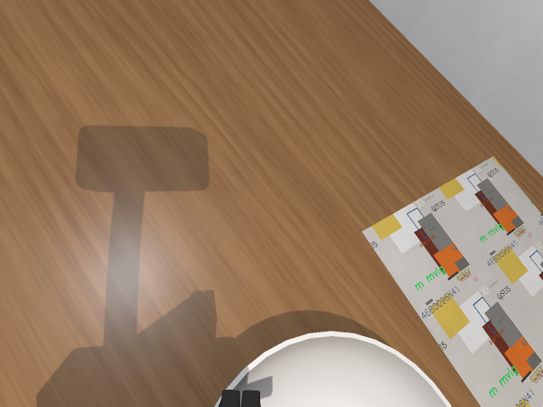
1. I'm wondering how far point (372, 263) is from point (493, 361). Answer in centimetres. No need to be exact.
approximately 13 cm
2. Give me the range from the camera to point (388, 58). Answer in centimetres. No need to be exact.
approximately 45 cm
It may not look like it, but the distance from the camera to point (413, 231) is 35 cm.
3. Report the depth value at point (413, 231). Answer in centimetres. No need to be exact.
35 cm
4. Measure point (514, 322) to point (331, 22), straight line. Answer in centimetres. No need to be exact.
approximately 37 cm
